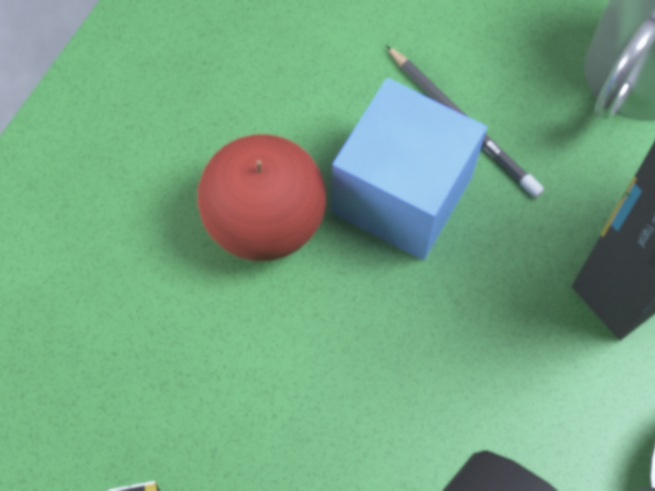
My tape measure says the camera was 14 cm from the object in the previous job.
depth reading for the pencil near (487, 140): 69.4 cm
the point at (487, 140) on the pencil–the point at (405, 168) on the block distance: 8.8 cm
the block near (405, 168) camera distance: 62.6 cm
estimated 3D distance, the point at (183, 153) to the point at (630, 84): 26.2 cm
